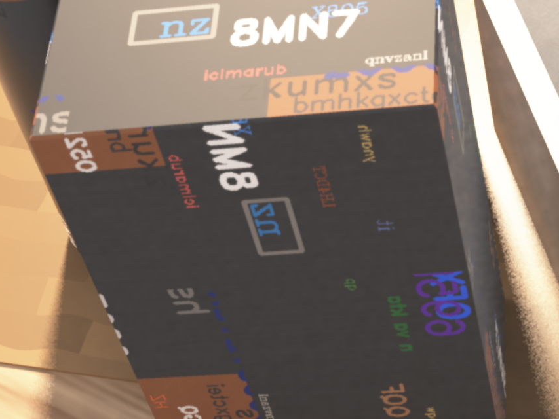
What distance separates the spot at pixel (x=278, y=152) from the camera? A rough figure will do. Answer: Around 42 cm
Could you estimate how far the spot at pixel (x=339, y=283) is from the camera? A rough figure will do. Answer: Around 46 cm
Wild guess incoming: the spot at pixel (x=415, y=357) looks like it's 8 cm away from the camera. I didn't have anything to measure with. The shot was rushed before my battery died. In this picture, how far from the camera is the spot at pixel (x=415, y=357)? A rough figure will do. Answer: Around 48 cm
